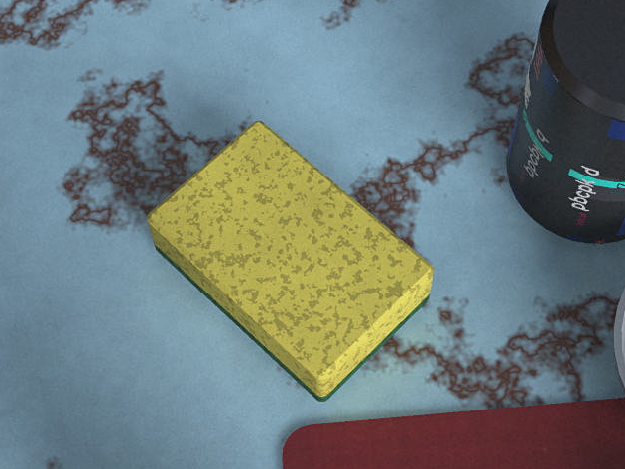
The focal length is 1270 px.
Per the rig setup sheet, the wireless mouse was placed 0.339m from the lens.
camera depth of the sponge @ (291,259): 0.519m
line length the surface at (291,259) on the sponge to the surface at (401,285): 0.046m
